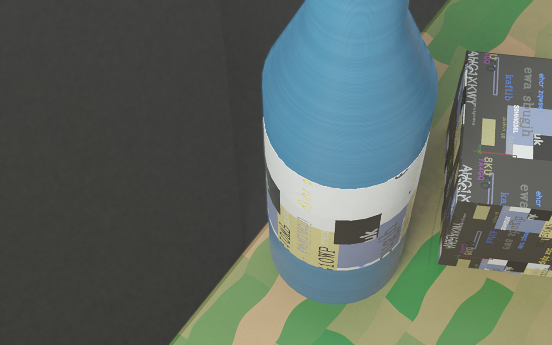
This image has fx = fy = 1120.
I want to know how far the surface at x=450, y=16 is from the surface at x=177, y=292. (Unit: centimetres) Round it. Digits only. 76
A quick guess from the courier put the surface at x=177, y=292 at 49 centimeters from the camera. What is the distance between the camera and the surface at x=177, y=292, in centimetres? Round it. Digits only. 126
